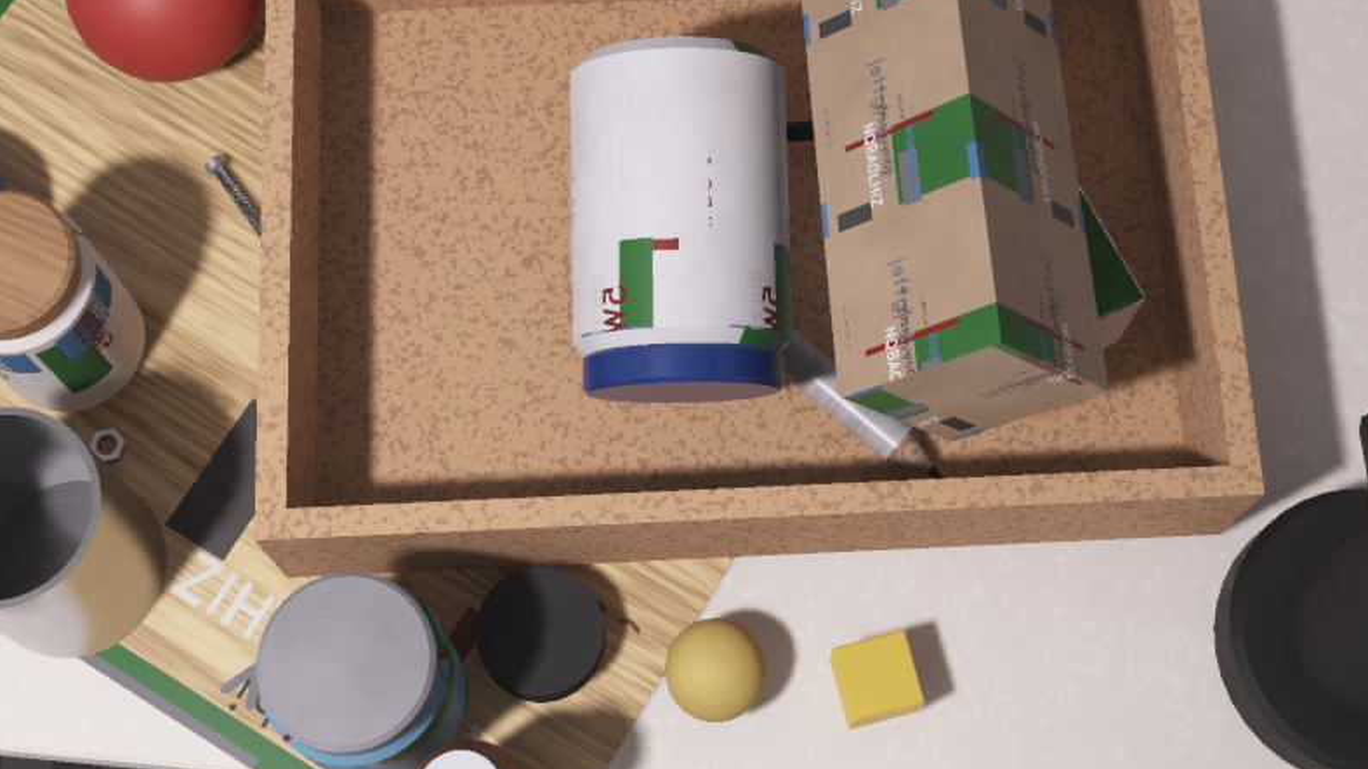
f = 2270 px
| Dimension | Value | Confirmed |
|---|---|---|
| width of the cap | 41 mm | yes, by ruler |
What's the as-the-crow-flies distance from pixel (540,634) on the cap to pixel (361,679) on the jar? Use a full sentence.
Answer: The segment joining pixel (540,634) on the cap and pixel (361,679) on the jar has a length of 88 mm.
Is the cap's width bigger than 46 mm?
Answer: No
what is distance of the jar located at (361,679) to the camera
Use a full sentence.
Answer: The camera depth at the jar located at (361,679) is 649 mm.
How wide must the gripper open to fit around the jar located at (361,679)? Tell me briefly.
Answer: For the jar located at (361,679), the width is 54 mm.
